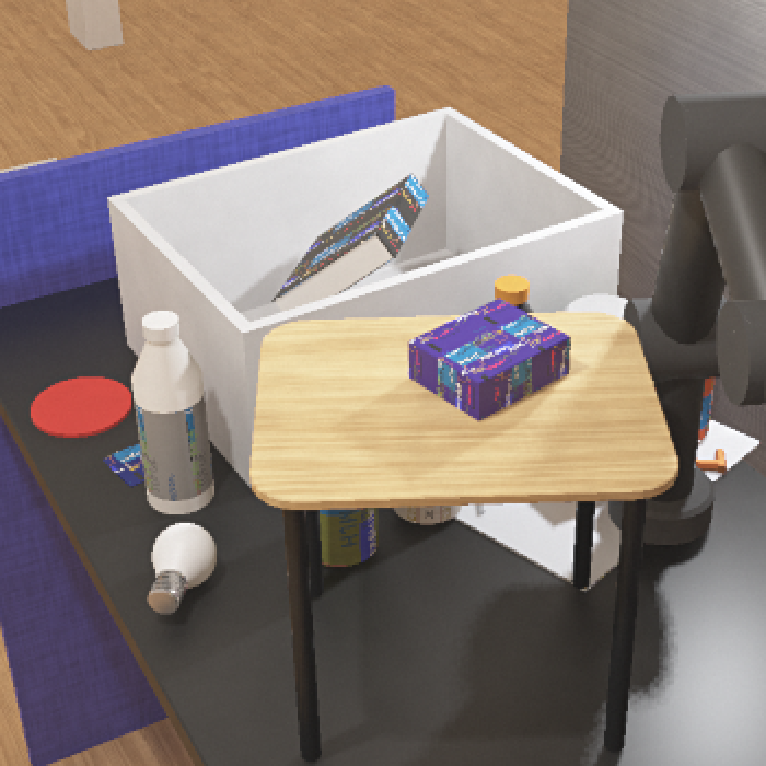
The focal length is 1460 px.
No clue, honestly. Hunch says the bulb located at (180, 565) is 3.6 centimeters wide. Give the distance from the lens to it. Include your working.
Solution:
Physical size ≈ 4.4 cm
Opposite edges: (155, 546), (194, 585)
Apparent size = sqrt((194 - 155)^2 + (585 - 546)^2) = 55 px
Distance = focal length * physical size / apparent size = 1460 * 4.4 / 55 = 116.8 cm
